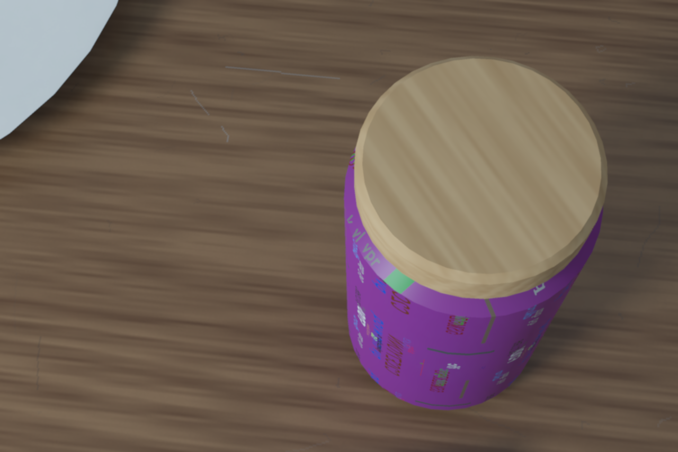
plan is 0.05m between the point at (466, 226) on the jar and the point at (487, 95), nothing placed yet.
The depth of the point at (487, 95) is 0.27m.
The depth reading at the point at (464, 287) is 0.26m.
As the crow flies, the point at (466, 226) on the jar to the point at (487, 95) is 0.04m.
